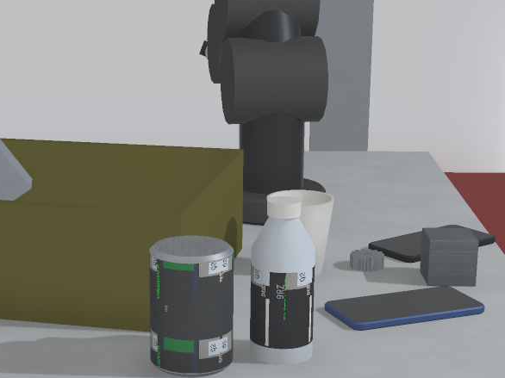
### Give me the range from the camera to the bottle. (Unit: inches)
~41.7 inches.

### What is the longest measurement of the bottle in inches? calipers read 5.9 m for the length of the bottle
It looks closer to 5.9 inches, so I'd double-check that 5.9 m.

